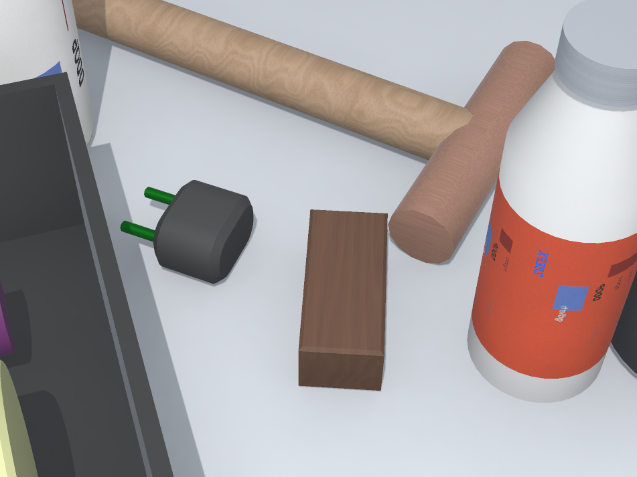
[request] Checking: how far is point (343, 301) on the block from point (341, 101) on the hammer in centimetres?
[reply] 10.5
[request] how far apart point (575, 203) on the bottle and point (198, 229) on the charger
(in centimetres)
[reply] 14.6
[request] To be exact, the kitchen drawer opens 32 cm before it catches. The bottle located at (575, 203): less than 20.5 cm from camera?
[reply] nope
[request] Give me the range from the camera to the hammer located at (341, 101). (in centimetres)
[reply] 45.6
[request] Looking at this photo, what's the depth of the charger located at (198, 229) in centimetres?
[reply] 40.4
